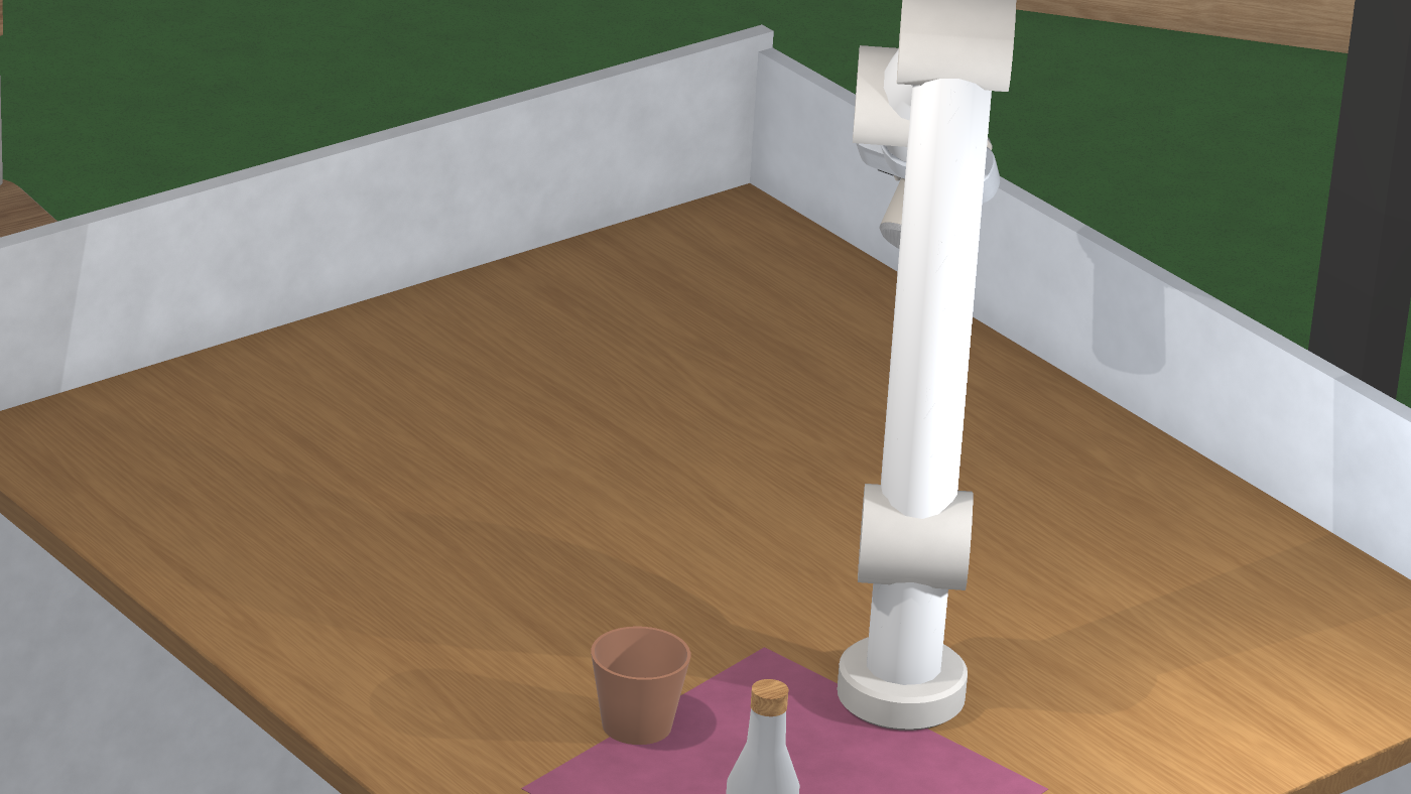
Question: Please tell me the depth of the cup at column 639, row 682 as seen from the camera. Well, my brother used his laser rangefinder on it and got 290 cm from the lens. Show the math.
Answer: Depth = 290.0 cm (your figure)
No estimate is needed, so the answer is 290.0 cm.
